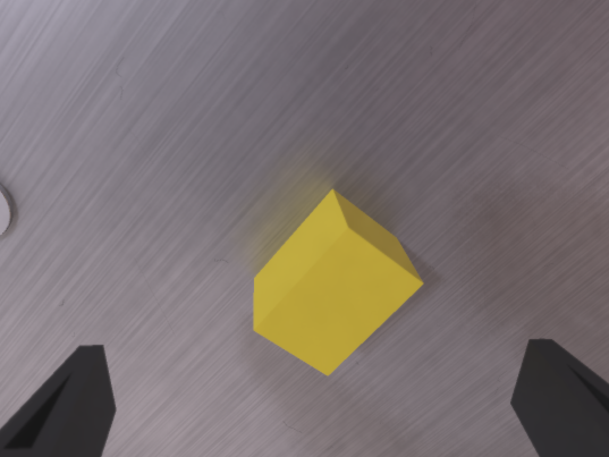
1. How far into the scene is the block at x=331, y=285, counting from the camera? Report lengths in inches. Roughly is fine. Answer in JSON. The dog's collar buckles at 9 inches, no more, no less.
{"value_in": 5}
